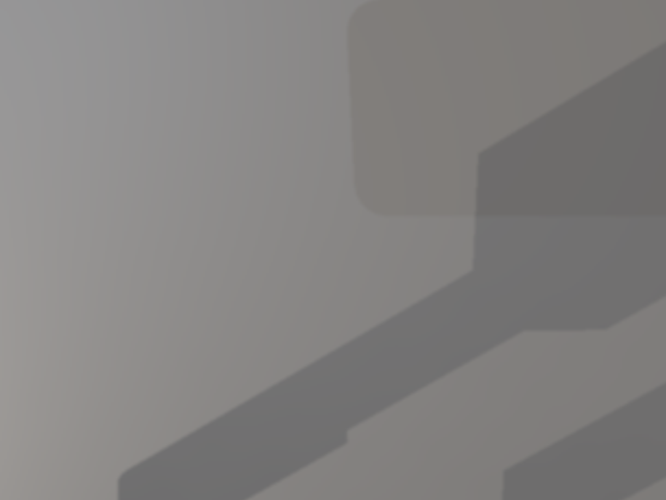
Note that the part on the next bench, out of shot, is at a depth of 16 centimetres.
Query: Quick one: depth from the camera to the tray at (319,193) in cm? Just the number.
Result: 10.7
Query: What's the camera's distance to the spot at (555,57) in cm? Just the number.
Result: 10.5
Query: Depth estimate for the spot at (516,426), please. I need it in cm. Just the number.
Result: 11.4
